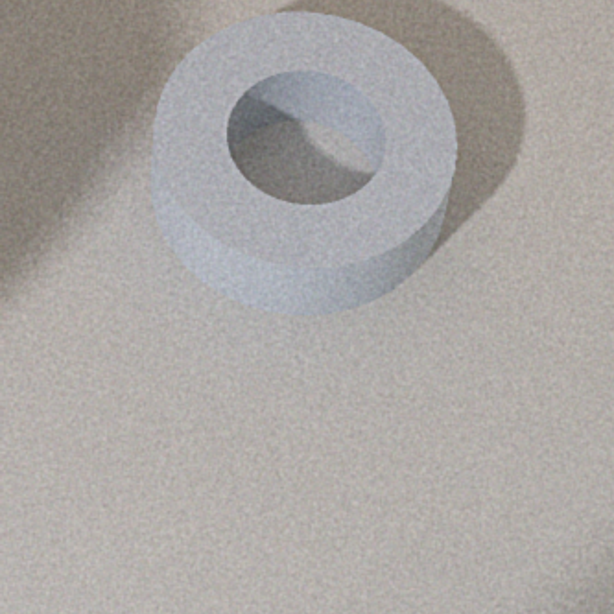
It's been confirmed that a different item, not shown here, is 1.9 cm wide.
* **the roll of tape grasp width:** 5.9 cm
